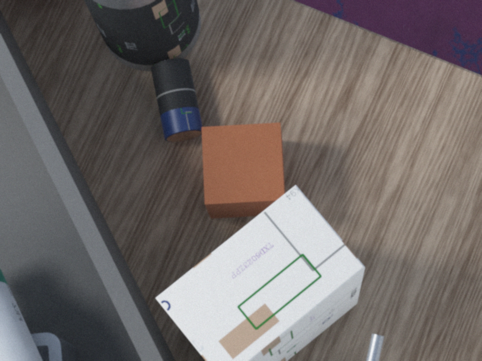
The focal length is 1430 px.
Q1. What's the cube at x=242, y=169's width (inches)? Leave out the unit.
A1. 2

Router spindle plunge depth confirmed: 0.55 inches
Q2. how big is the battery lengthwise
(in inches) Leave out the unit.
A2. 2.1

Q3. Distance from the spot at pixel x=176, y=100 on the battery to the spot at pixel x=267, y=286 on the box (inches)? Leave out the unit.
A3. 8.1

